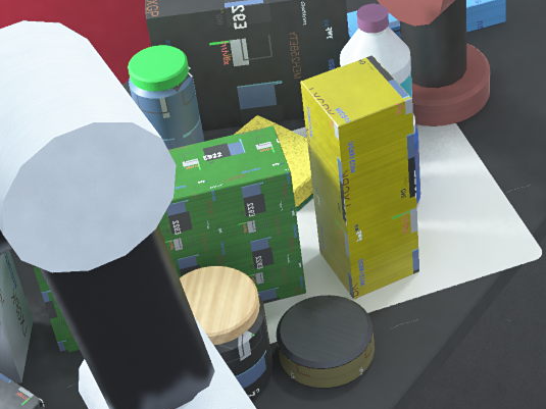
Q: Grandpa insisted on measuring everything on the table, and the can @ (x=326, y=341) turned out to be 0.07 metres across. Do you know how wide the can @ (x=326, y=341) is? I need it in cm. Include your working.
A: Real span: about 7.0 cm (your figure)
Answer: 7.0 cm
